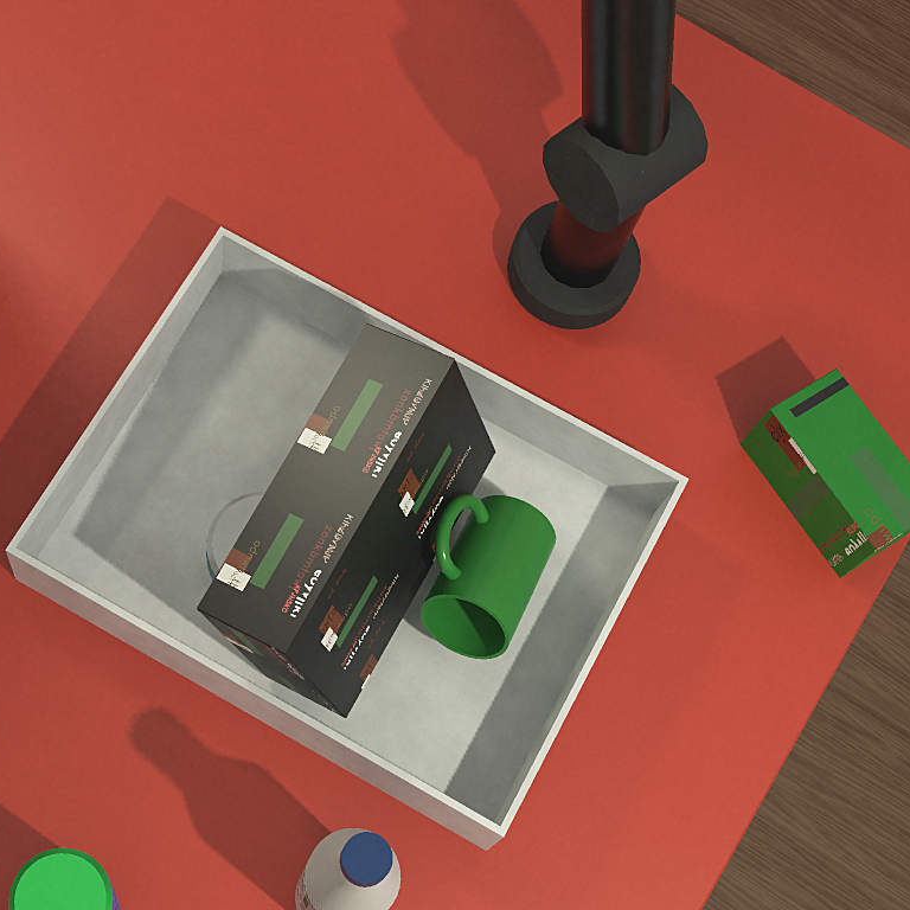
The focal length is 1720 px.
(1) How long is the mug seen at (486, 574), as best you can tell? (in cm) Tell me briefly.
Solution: It's about 11.9 cm long.
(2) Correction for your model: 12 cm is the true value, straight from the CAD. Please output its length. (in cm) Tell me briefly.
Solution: No need to estimate: it's 12 cm.
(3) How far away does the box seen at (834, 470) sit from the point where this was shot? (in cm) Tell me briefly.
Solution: The depth is 127.7 cm.
